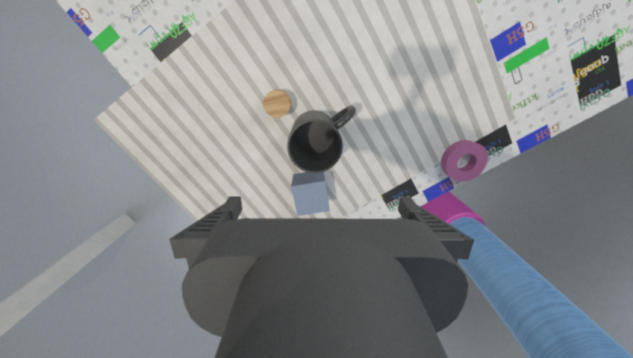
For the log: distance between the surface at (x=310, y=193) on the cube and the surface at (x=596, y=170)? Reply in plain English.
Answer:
1951 mm or so.
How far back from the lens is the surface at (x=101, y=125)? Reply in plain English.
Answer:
It's about 397 mm away.
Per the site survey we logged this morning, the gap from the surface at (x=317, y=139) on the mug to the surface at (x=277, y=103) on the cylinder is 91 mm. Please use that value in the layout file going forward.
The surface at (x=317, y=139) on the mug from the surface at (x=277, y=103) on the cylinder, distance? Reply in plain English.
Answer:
It comes to 91 mm.
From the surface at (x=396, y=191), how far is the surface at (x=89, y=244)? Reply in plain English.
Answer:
It comes to 1527 mm.
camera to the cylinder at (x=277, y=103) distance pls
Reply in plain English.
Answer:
The camera is 358 mm from the cylinder at (x=277, y=103).
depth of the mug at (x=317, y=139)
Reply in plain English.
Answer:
412 mm from the camera.
